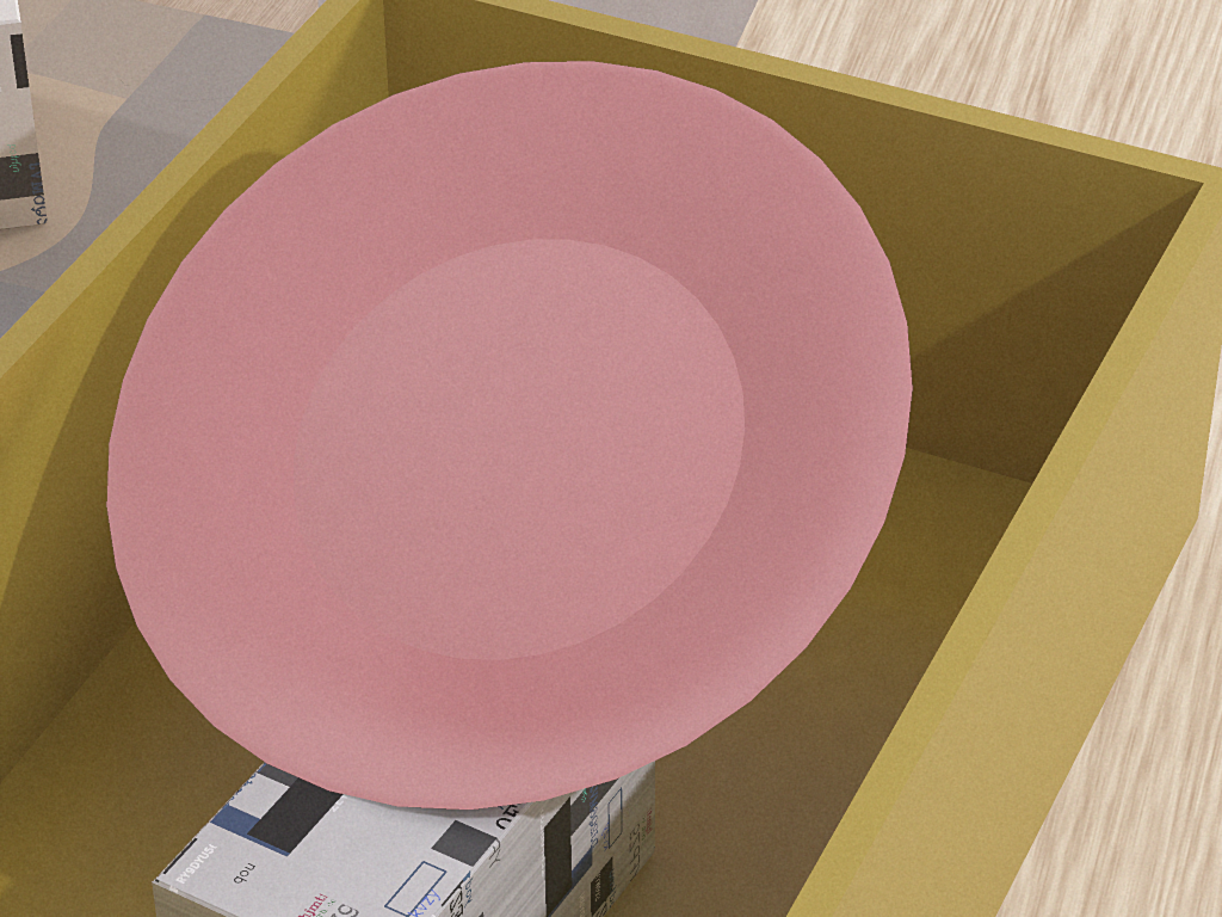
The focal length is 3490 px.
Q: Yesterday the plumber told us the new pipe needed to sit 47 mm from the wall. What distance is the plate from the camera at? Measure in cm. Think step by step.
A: True span ~ 20.1 cm
Edge pixels: (136, 621), (880, 249)
Span in the image = sqrt((880 - 136)**2 + (621 - 249)**2) = 832 px
Depth = focal length * true span / span in the image = 3490 * 20.1 / 832 = 84.3 cm
